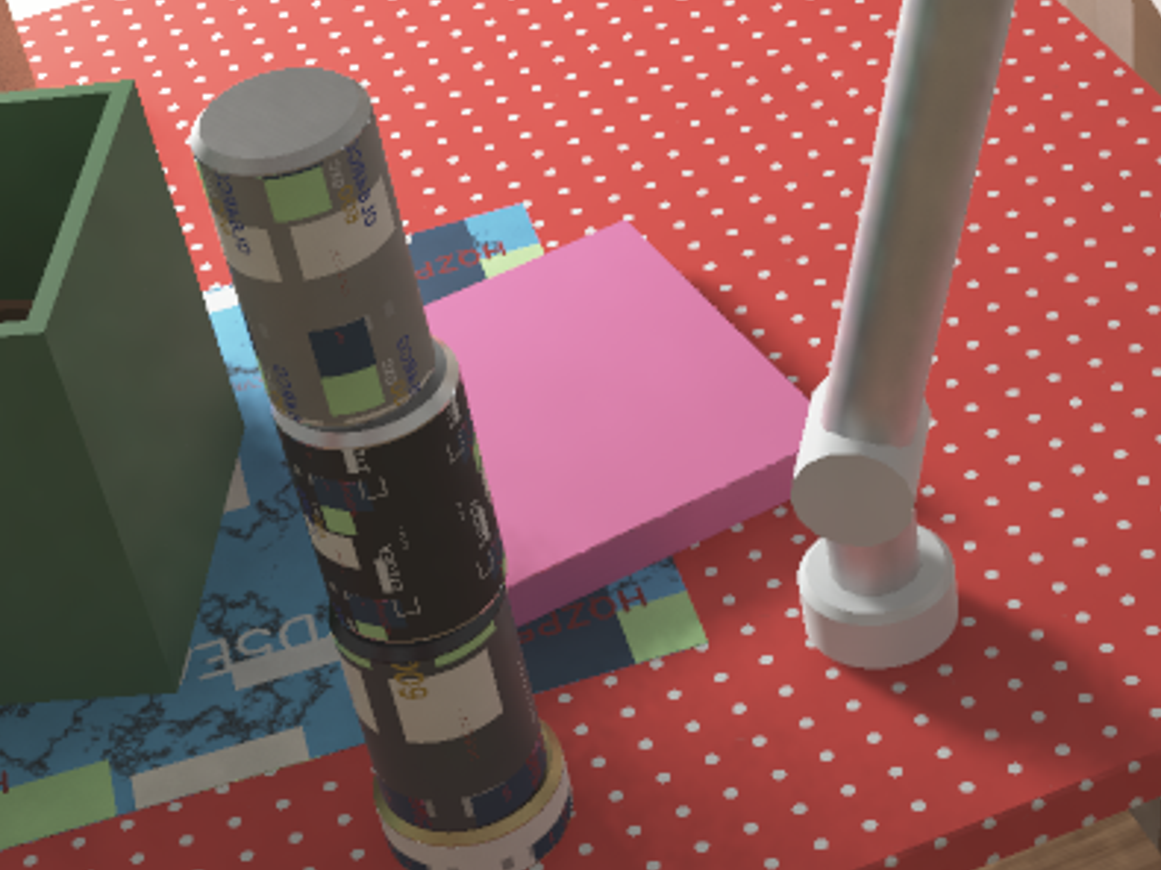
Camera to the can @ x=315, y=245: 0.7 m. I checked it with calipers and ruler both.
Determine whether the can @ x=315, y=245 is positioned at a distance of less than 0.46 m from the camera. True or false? False
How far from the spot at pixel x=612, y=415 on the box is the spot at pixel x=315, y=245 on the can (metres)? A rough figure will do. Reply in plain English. I get 0.31 m.
